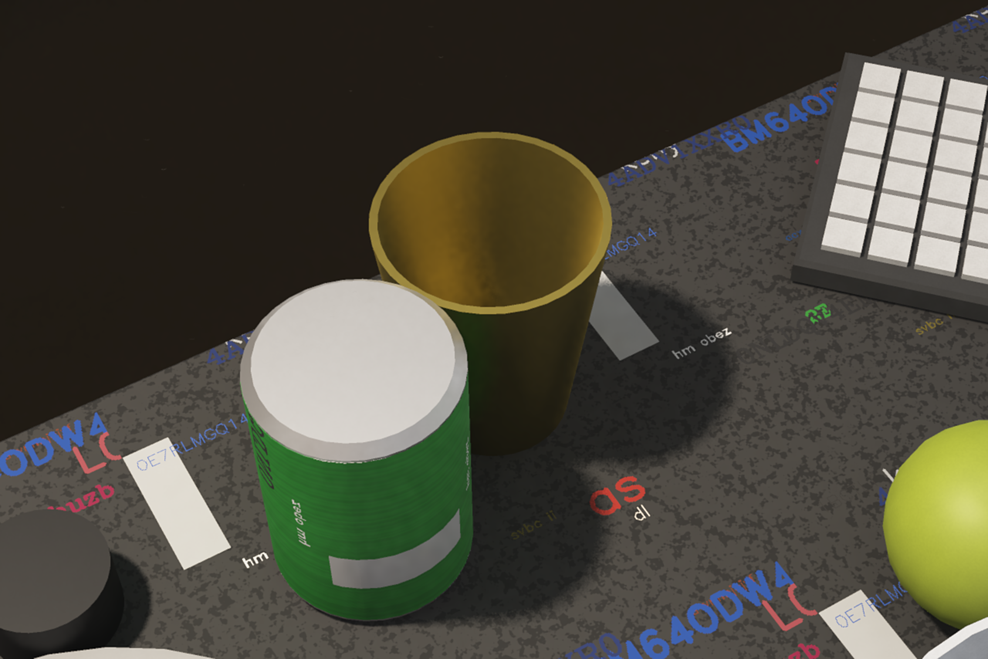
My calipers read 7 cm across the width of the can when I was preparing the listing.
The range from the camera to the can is 55 cm.
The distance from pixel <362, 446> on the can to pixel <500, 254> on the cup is 15 cm.
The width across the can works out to 7 cm.
